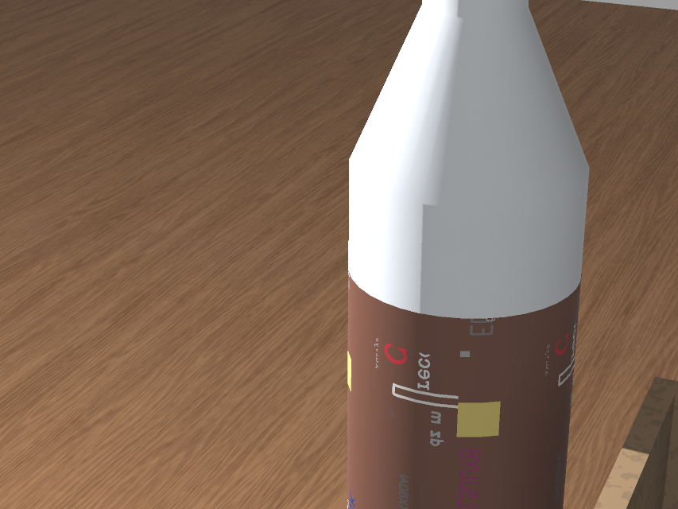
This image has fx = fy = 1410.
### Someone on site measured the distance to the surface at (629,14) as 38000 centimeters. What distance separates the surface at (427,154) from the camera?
41.7 centimeters

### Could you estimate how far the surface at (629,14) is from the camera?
Roughly 472.8 centimeters. The 38000 centimeters figure must have the wrong number or unit.

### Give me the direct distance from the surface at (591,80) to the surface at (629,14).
80.2 centimeters

